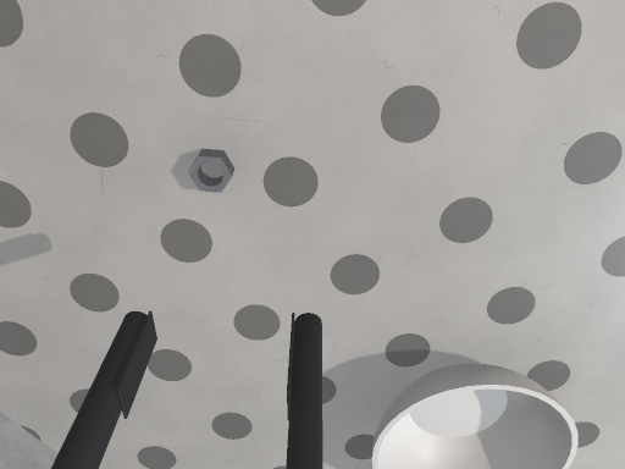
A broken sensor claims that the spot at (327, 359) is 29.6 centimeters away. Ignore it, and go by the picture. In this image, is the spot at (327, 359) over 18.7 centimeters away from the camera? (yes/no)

yes

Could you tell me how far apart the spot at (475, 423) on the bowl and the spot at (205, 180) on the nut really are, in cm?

21 centimeters

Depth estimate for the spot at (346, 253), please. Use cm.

24.7 centimeters

